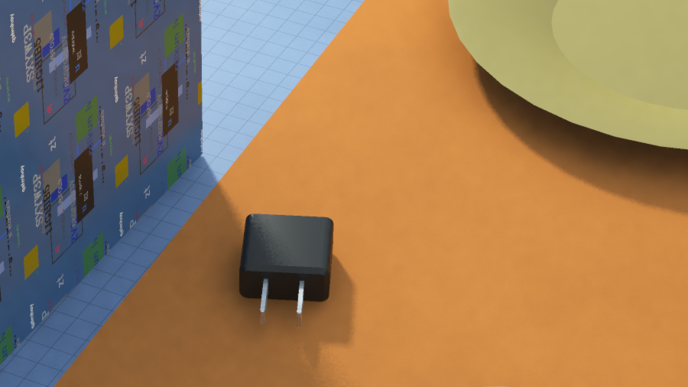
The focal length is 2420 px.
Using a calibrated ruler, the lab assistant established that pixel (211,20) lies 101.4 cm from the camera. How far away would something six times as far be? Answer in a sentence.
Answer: Going by the figure you gave, it's 608.4 cm.
